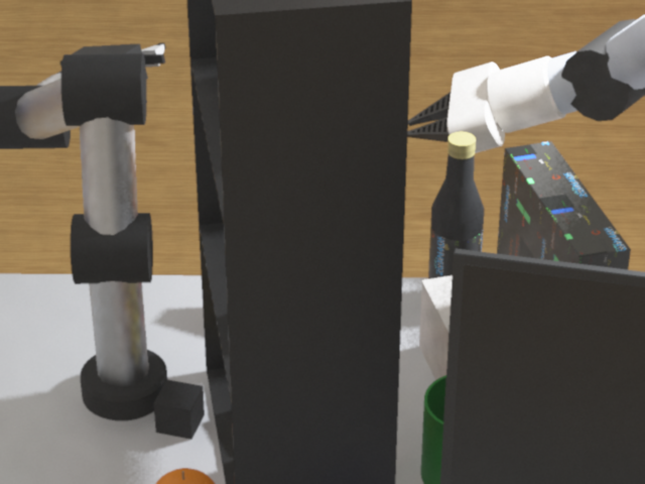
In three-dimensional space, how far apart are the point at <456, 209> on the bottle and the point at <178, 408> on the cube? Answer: 0.38 meters
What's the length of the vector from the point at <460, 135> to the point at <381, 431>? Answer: 0.42 meters
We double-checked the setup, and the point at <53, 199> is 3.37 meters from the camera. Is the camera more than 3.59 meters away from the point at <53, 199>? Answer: No
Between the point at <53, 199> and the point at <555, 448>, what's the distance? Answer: 2.24 meters
